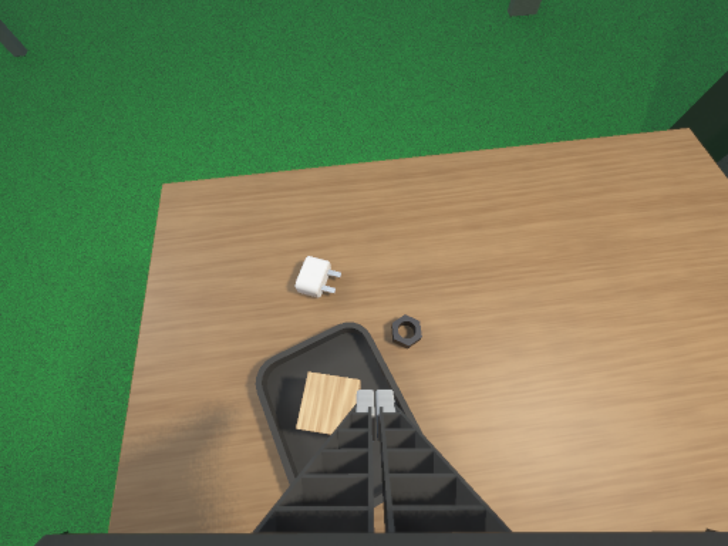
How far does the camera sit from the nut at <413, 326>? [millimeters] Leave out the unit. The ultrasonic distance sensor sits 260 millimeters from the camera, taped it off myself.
394

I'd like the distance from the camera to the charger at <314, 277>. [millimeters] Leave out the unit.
404

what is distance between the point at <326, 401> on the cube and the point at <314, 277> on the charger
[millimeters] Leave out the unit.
145

